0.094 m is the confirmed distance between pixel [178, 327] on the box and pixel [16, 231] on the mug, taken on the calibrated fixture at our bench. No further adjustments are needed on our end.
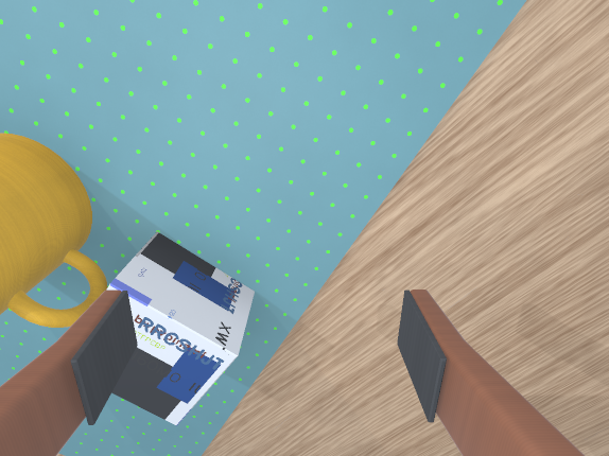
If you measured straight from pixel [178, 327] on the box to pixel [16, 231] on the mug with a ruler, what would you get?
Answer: The stated value is 0.094 m.
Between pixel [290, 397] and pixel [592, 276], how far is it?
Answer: Straight line: 0.241 m.
